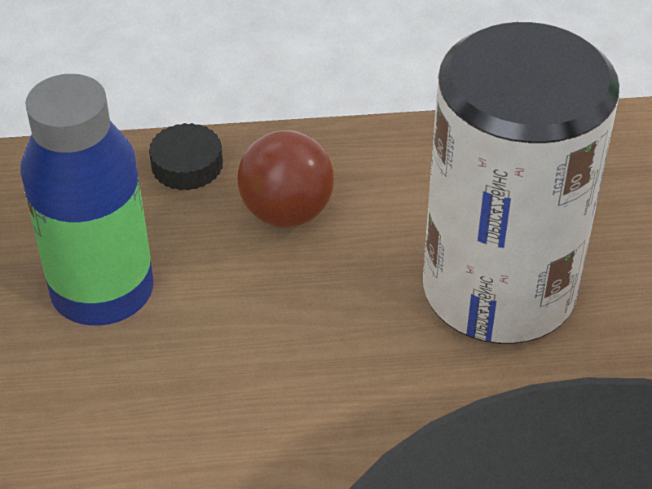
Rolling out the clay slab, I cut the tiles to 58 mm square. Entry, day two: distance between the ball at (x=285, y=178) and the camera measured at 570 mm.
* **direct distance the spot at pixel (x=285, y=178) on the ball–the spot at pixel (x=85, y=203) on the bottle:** 96 mm.
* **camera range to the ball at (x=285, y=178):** 570 mm.
